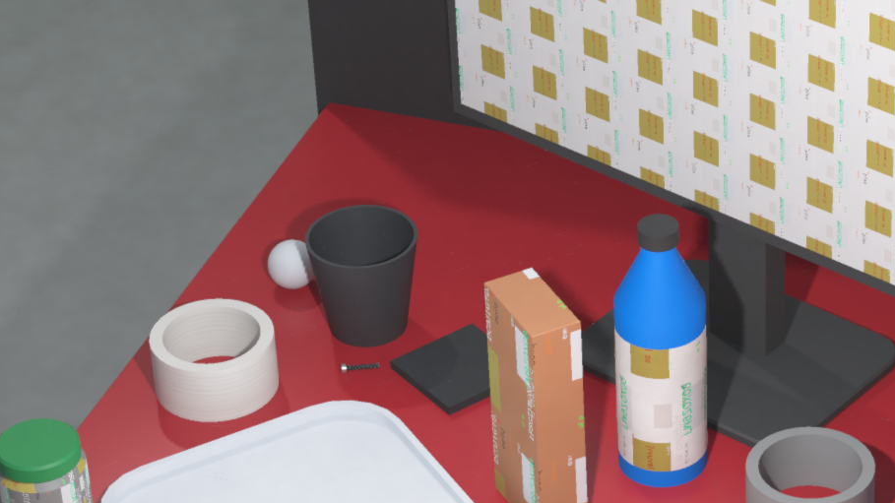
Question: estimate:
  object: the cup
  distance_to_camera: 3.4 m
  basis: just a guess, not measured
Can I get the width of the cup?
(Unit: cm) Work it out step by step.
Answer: Distance ~ 269.0 cm
Edges: (315, 276), (412, 276)
Span in pixels = 412 - 315 = 97 px
Focal length ~ 3450 px
Physical span = distance * span in pixels / focal length = 269.0 * 97 / 3450 = 7.6 cm
